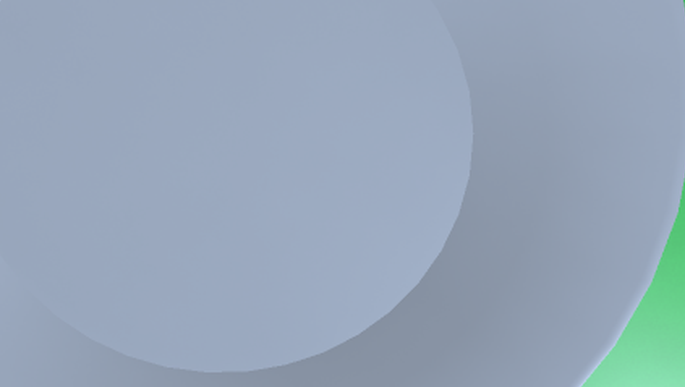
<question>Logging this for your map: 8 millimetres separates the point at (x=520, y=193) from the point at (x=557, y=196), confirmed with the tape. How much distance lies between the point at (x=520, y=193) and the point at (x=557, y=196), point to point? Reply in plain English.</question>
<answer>According to the information above, 8 millimetres.</answer>
